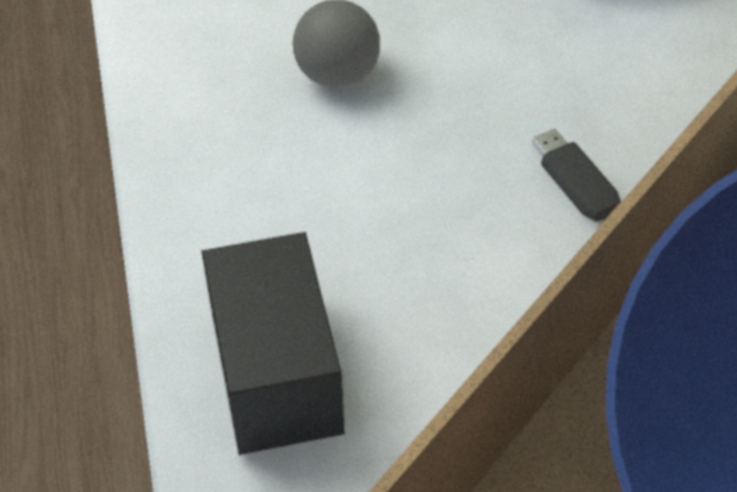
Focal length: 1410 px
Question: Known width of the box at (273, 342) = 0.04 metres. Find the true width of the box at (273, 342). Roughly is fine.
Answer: 0.04 metres

